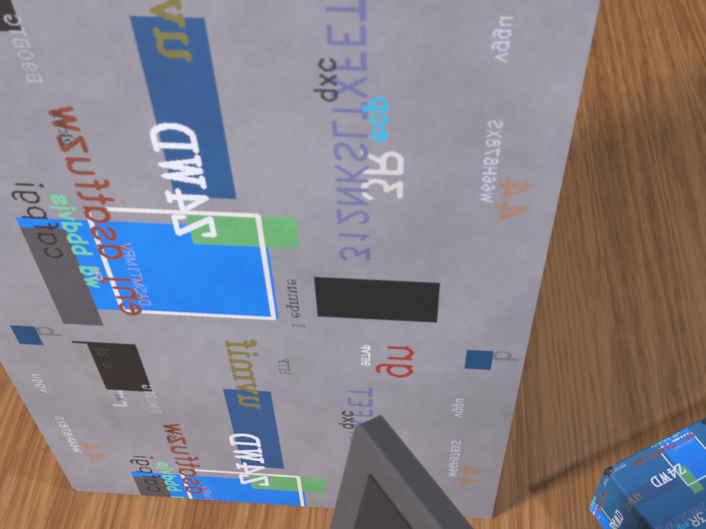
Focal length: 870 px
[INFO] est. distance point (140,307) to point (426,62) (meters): 0.141
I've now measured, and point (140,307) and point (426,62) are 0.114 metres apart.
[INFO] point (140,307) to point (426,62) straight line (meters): 0.114
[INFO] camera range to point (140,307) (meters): 0.243
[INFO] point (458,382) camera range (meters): 0.258
